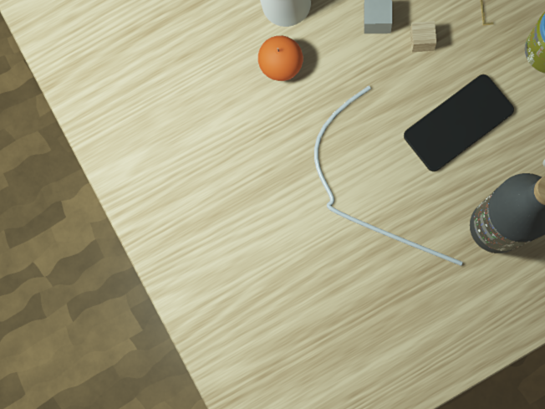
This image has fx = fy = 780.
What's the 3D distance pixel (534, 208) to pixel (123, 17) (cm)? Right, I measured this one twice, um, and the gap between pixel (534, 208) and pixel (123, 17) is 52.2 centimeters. 52.2 centimeters
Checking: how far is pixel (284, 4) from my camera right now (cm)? 82.4 centimeters
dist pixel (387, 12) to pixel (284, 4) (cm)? 11.5 centimeters
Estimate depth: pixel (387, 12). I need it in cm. 84.4 centimeters
